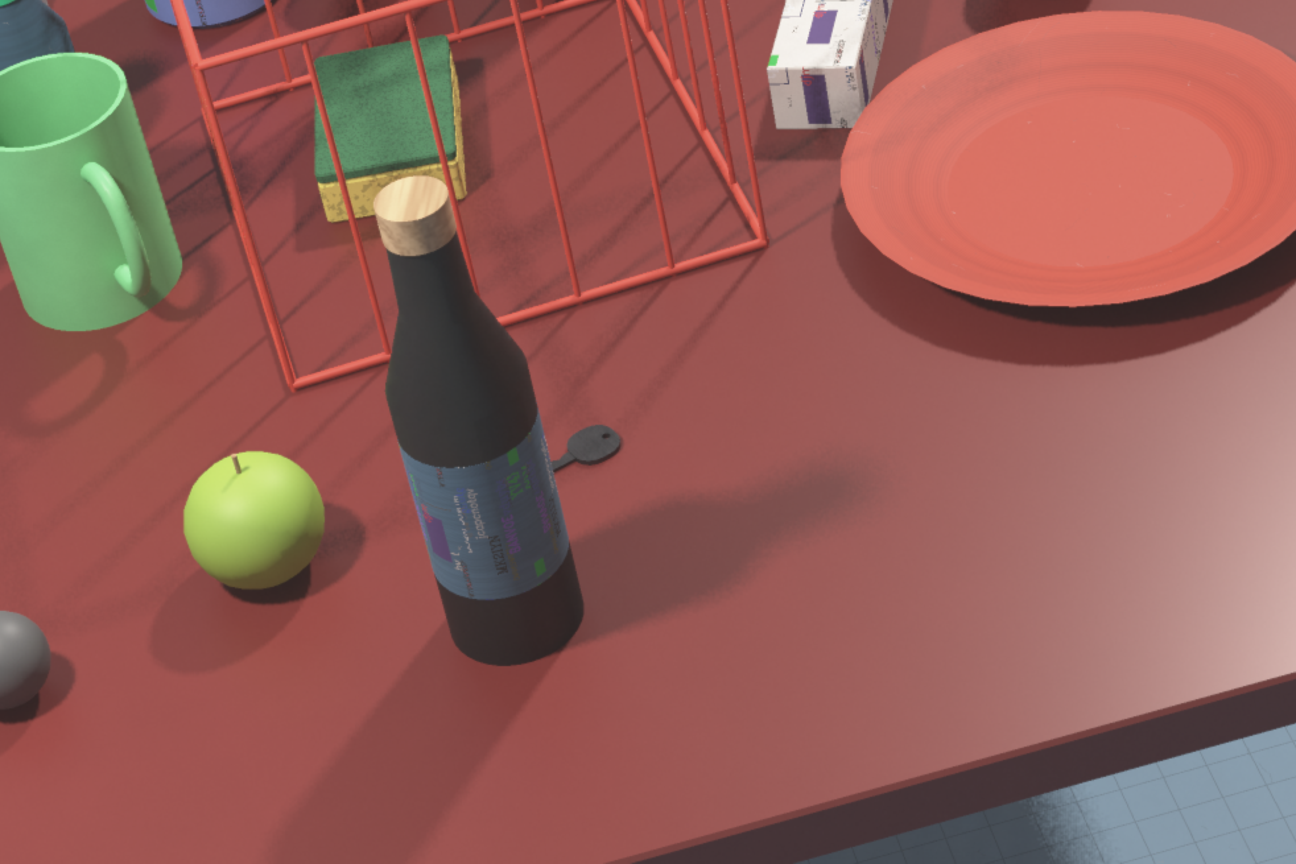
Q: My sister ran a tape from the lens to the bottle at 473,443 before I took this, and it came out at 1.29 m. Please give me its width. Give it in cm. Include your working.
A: Depth = 129.0 cm, as given
Endpoints: (397, 437), (535, 403)
Size in pixels = sqrt((535 - 397)^2 + (437 - 403)^2) = 142 px
Focal length: about 3130 px
Real size = depth * size in pixels / focal length = 129.0 * 142 / 3130 = 5.9 cm
